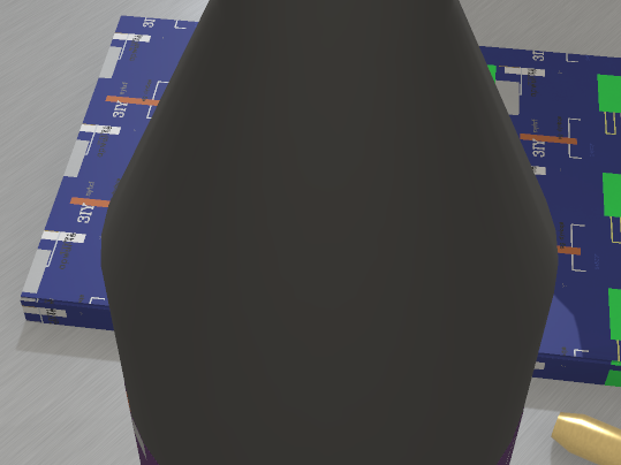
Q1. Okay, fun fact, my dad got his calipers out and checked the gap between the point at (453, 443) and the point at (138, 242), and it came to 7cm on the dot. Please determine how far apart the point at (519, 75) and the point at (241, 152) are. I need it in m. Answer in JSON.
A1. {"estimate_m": 0.403}

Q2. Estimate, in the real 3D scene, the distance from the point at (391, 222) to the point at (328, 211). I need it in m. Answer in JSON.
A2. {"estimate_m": 0.011}

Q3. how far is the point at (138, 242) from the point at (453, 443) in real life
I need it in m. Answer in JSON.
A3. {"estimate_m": 0.07}

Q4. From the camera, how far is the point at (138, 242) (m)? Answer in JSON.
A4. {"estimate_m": 0.217}

